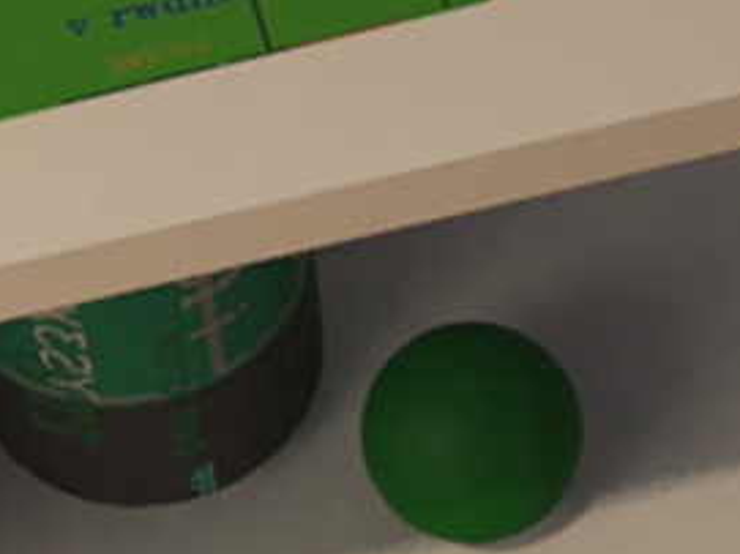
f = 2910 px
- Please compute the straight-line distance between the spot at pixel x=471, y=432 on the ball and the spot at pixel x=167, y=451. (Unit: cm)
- Around 5.5 centimetres.
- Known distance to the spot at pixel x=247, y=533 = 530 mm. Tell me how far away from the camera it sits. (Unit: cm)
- 53 centimetres.
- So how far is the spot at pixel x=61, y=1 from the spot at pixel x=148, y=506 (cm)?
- Around 21.1 centimetres.
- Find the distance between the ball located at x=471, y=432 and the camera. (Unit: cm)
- Around 49.7 centimetres.
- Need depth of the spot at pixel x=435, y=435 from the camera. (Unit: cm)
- Around 49.8 centimetres.
